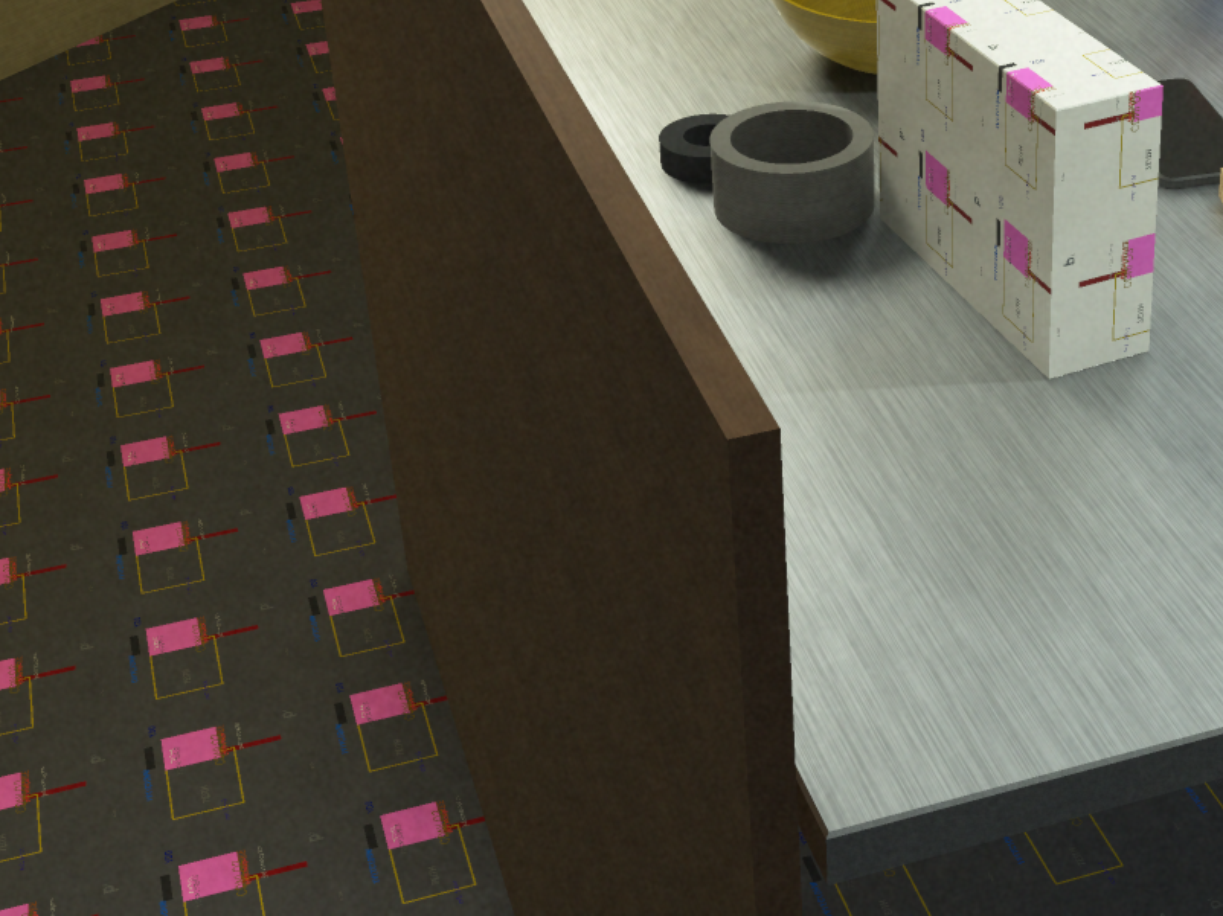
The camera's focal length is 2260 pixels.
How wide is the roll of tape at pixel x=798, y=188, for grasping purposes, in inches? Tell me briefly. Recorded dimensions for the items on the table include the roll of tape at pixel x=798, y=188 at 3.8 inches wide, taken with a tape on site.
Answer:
3.8 inches wide.
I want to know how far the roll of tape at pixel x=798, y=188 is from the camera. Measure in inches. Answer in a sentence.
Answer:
It's 52.9 inches away.
